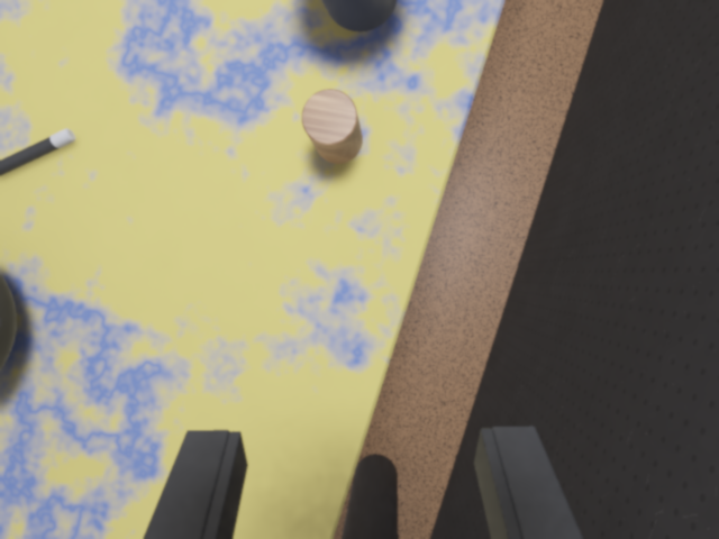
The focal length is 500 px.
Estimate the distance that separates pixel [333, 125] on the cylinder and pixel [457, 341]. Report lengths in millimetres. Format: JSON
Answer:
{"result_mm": 812}
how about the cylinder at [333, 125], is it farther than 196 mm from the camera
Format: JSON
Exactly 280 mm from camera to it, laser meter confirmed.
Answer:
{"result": true}
